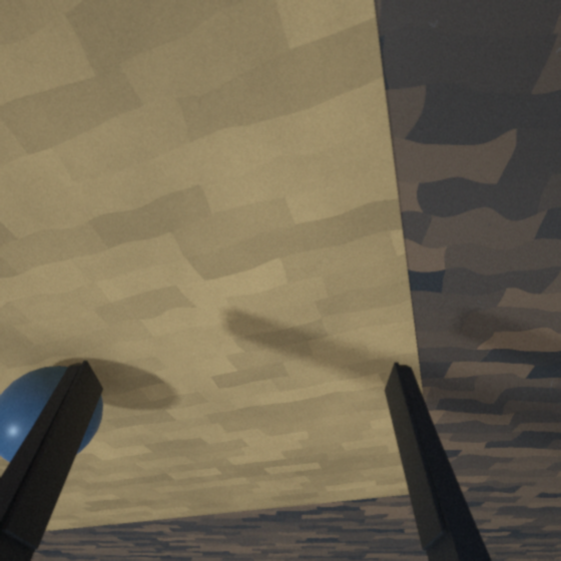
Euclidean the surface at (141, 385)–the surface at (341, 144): 14.1 cm.
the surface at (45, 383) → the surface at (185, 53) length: 12.9 cm.
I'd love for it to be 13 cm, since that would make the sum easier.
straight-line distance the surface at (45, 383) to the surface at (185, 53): 12.9 cm.
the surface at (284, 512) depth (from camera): 30.7 cm.
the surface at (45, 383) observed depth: 14.1 cm.
